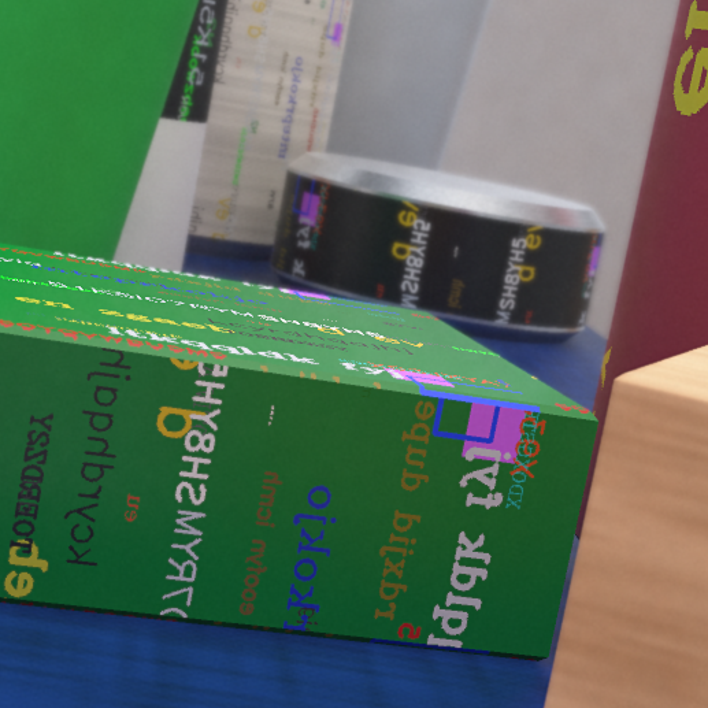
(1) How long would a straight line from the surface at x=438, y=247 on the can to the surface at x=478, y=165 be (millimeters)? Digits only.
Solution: 4292
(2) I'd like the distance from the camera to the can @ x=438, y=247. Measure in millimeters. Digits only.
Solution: 505
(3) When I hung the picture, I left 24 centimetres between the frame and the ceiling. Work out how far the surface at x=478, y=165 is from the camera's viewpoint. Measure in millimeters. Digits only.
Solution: 4769
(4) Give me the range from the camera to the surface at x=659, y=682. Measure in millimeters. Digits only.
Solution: 147
